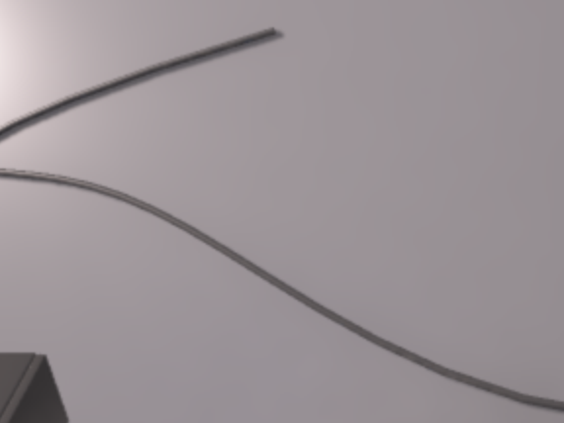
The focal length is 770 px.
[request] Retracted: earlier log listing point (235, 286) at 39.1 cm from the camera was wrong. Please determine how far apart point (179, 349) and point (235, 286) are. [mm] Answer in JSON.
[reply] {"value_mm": 32}
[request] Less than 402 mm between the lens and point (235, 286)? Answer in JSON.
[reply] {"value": true}
